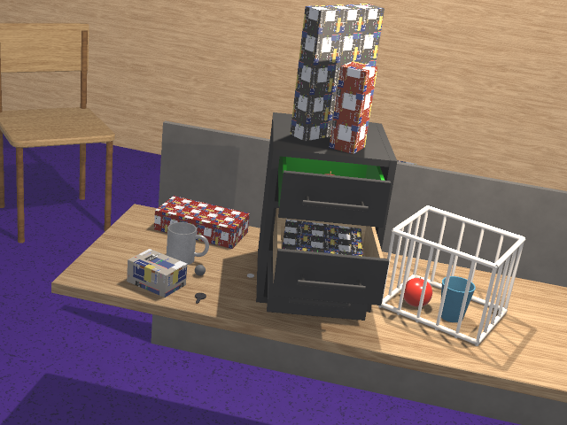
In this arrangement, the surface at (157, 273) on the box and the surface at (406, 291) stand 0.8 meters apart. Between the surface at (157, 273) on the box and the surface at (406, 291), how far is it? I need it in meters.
0.8
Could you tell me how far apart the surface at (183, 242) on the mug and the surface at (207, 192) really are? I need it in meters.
0.76
